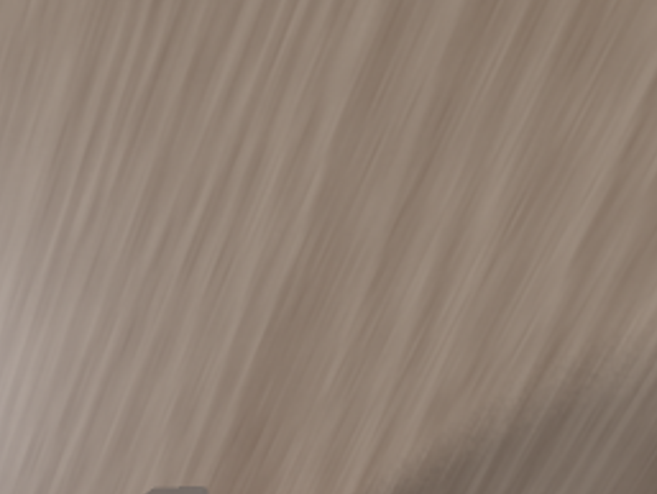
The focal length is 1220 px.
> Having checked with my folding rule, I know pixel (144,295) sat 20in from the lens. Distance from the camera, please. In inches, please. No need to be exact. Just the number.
20
